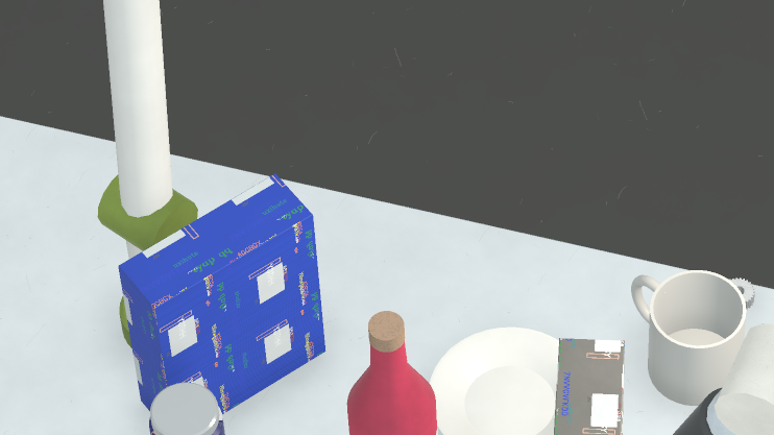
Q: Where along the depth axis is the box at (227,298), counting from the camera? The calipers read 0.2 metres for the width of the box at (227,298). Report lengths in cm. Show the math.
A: Actual size ≈ 20.0 cm (your figure)
Edges: (134, 360), (316, 254)
Apparent size = √((316 − 134)² + (360 − 254)²) = 211 px
Focal length ≈ 3510 px
Distance = focal length × actual size / apparent size = 3510 × 20.0 / 211 = 332.7 cm
